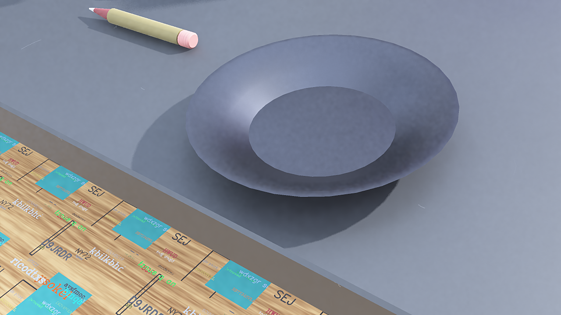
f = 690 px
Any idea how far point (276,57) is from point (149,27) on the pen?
4.2 inches.

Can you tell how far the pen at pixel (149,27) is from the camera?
18 inches.

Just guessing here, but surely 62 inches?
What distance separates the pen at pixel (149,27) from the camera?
18 inches.

